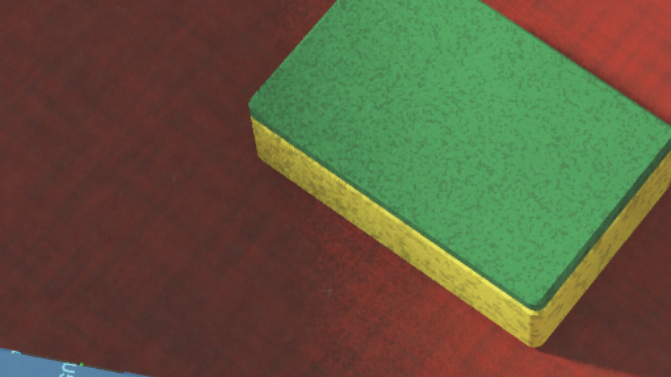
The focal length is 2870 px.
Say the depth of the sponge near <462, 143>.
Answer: Approximately 76.1 cm.
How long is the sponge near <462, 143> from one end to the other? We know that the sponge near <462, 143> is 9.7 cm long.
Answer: No need to estimate: it's 9.7 cm.
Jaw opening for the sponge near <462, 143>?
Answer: 6.6 cm wide.
